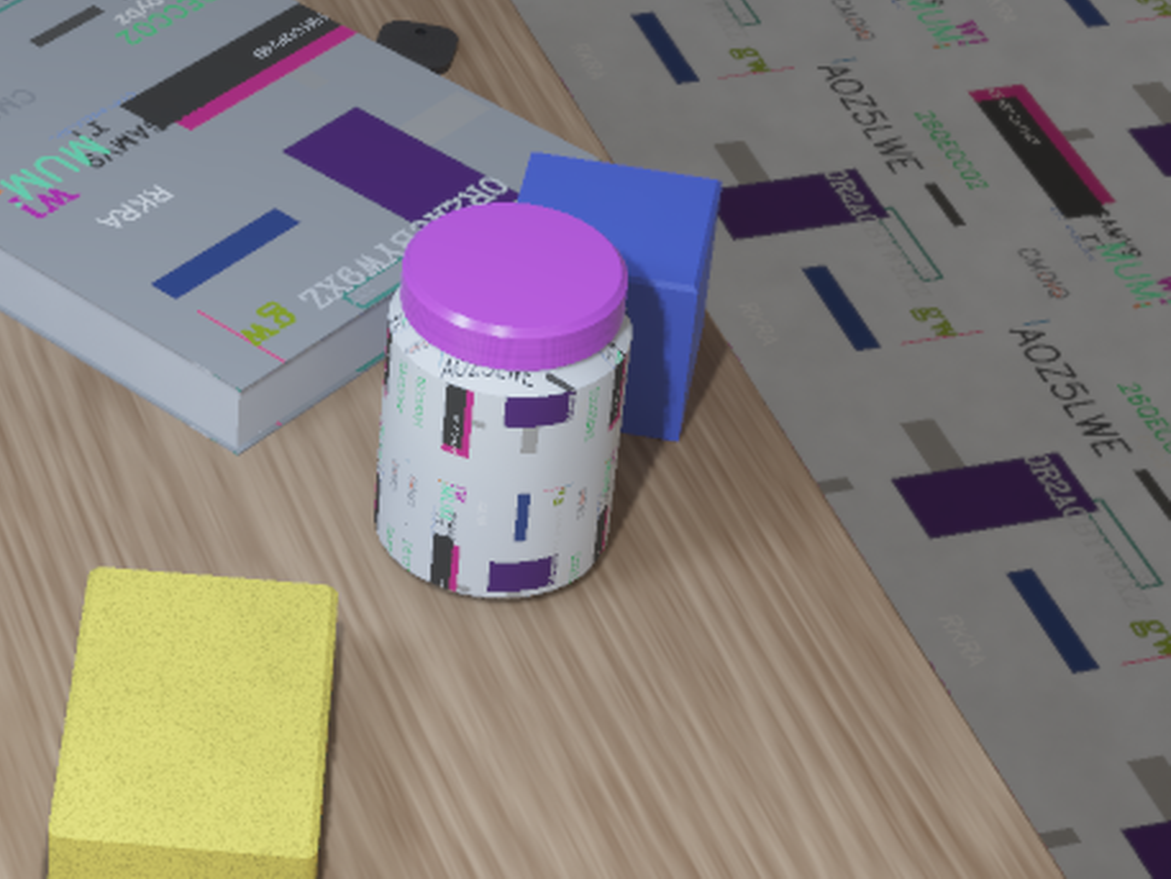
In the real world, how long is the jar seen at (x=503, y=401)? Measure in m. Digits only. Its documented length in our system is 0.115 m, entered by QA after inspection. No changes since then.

0.115

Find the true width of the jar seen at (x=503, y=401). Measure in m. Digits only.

0.068

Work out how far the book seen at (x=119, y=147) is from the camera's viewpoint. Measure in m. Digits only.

1.325

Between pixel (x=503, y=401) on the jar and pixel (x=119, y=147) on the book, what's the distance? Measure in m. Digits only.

0.23

